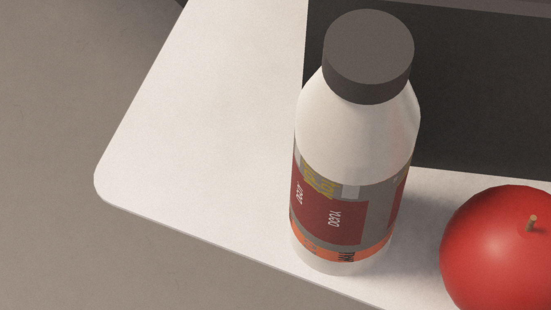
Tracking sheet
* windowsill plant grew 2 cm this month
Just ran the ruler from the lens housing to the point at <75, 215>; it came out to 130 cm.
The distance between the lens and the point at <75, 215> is 130 cm.
